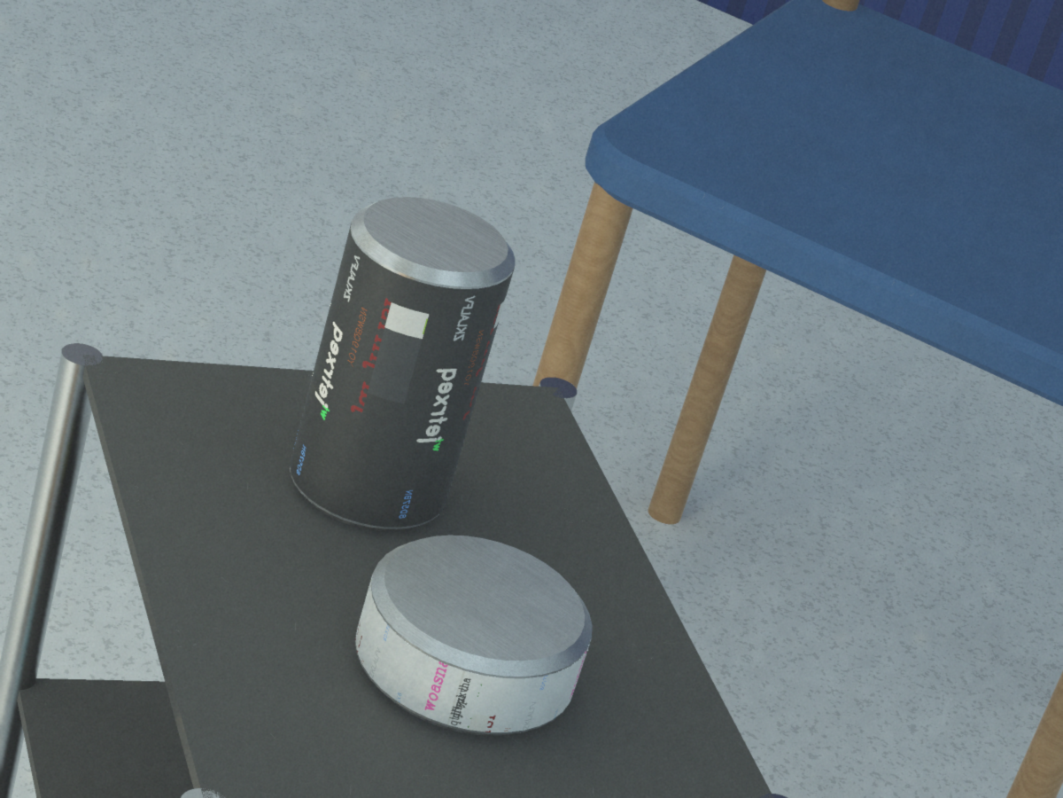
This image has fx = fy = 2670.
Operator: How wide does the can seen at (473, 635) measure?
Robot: 83 millimetres
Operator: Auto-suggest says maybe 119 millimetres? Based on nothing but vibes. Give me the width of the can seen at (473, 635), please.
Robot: 83 millimetres
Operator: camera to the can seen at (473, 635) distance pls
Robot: 973 millimetres
